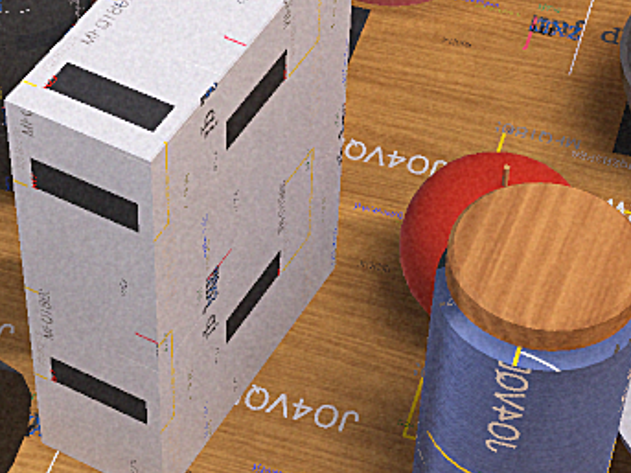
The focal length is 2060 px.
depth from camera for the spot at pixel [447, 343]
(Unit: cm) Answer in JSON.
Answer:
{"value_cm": 73.9}
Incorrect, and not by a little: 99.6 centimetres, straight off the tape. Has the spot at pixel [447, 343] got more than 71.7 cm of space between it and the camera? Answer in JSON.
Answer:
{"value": true}
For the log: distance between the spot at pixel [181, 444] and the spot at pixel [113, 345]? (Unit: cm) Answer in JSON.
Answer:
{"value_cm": 9.4}
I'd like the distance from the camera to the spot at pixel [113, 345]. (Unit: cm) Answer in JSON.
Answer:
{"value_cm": 103.4}
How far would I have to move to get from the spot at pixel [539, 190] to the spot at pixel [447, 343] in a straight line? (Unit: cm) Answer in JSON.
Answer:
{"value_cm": 8.8}
